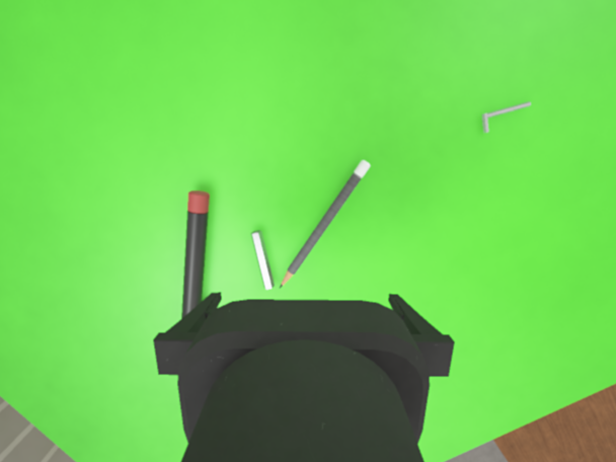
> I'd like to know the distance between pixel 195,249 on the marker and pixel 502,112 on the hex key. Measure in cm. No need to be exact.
23 cm
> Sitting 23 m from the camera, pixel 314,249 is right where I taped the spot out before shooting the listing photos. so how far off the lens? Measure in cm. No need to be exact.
That 23 m doesn't fit this picture. I'd estimate 23 cm.
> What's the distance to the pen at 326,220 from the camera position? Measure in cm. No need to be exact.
21 cm
